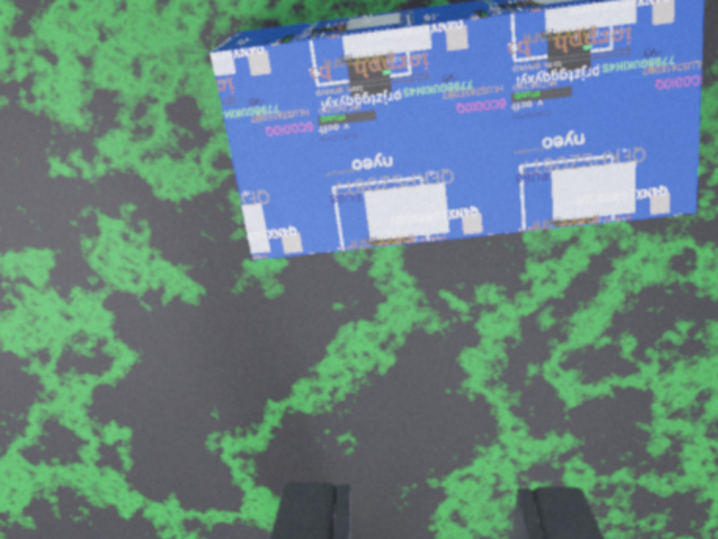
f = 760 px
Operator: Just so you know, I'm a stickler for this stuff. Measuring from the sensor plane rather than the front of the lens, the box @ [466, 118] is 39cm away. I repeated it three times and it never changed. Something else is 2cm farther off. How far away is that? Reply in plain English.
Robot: Going by the figure you gave, it's 41cm.
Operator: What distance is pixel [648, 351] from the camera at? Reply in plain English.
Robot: The depth is 52.9cm.
